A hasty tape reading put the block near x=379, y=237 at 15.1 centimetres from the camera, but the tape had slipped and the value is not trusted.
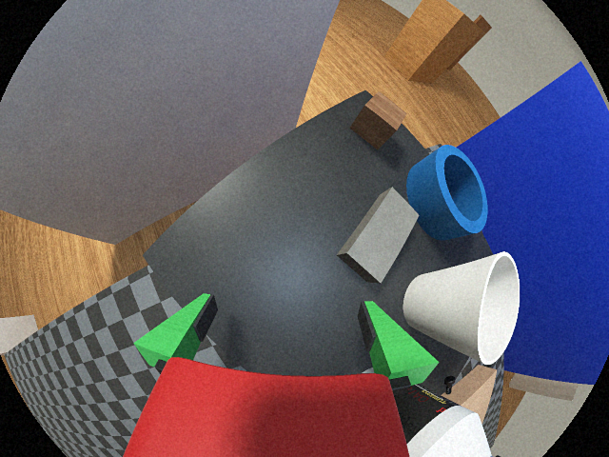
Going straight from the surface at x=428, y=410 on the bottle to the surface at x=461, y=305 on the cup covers 7.6 centimetres.
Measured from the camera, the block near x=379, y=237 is 16 centimetres away.
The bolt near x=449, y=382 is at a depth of 16 centimetres.
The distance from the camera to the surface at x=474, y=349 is 8.4 centimetres.
